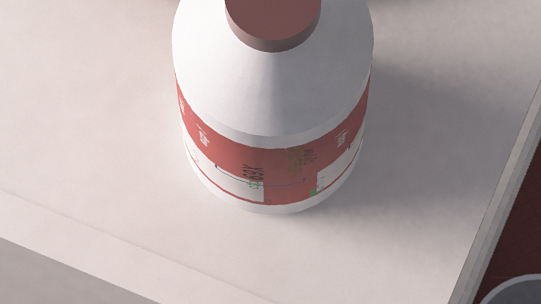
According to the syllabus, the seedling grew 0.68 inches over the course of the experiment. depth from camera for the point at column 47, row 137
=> Somewhere near 39.7 inches.
